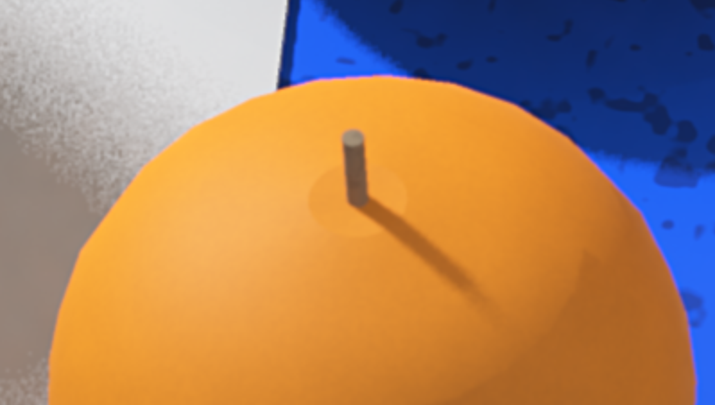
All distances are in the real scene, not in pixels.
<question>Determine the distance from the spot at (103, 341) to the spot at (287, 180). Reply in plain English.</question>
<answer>Just about 28 millimetres.</answer>
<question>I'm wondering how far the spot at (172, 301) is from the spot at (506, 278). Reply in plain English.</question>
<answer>I'd say 37 millimetres.</answer>
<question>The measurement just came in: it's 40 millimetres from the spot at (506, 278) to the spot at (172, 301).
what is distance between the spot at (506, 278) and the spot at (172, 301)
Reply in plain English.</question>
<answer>40 millimetres, going by the figure you gave.</answer>
